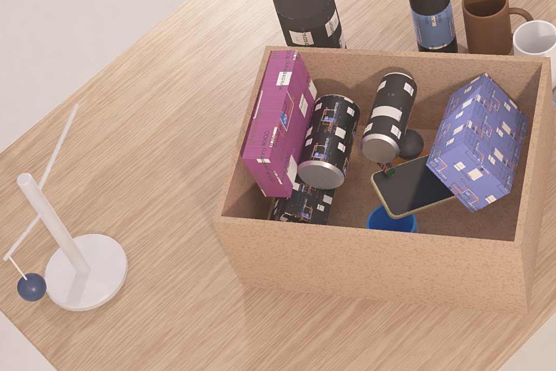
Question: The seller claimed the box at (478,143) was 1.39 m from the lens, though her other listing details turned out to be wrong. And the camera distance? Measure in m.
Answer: 1.6 m

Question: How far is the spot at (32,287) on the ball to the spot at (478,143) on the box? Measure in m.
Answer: 0.63 m

